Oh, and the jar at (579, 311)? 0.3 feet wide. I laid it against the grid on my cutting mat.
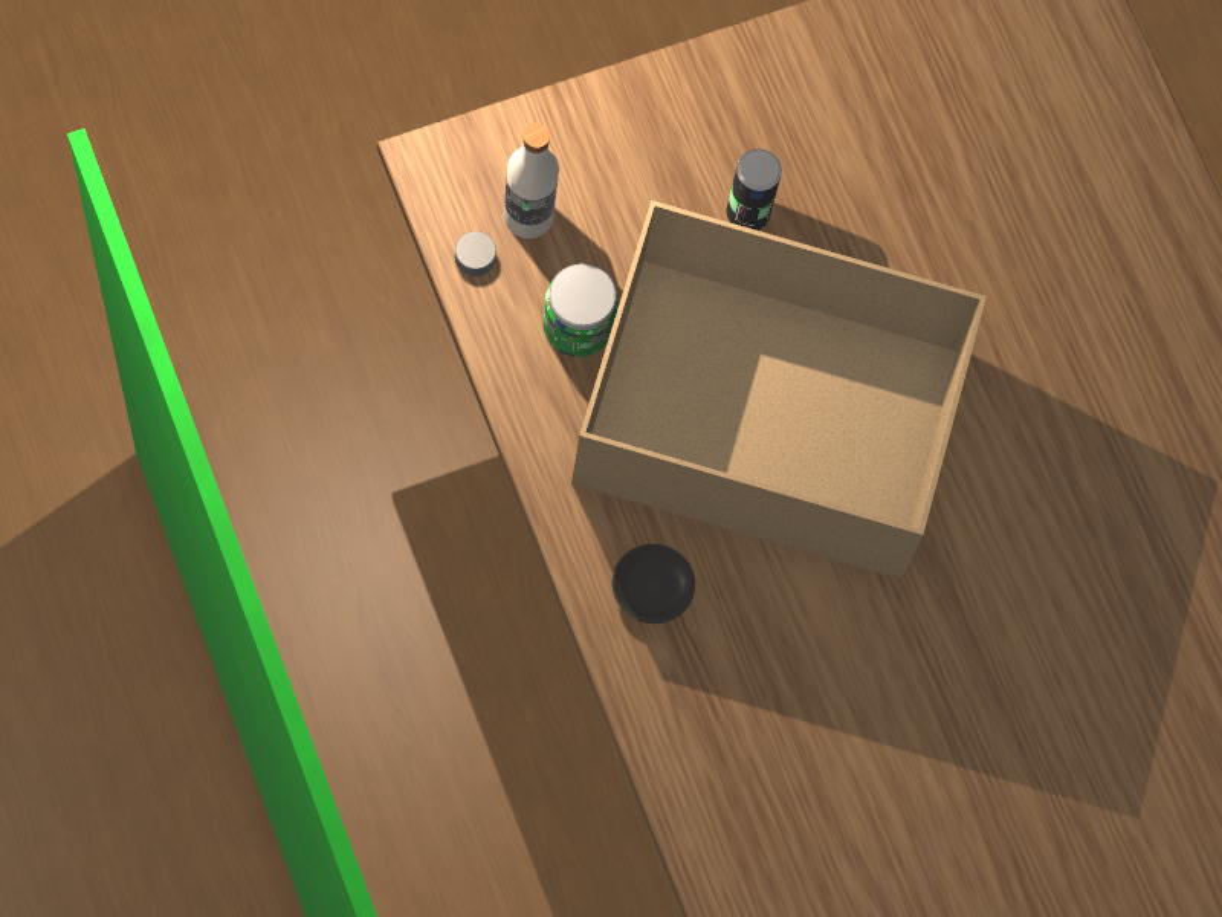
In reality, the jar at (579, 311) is 0.3 feet wide.
